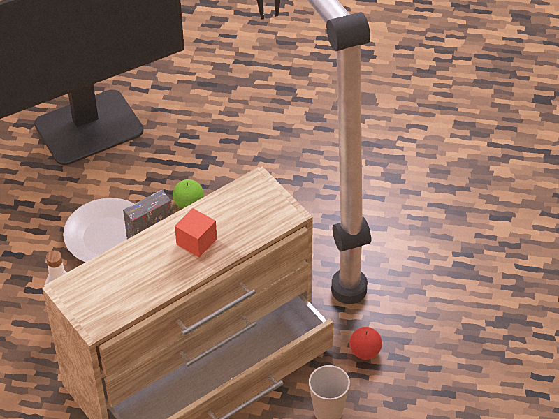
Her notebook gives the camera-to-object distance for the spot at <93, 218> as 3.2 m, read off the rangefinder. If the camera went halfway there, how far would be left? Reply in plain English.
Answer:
That would be 1.6 m.
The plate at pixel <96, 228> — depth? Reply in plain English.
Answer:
3.19 m.
